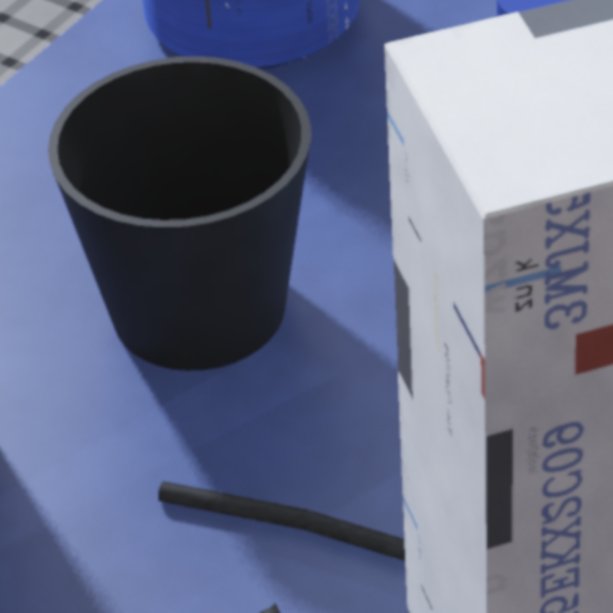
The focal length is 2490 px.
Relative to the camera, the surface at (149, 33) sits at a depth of 97.7 centimeters.
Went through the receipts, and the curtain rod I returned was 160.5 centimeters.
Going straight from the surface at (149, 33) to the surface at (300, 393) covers 20.6 centimeters.
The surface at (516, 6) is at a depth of 74.7 centimeters.
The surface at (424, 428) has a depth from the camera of 57.4 centimeters.
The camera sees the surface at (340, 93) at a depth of 94.5 centimeters.
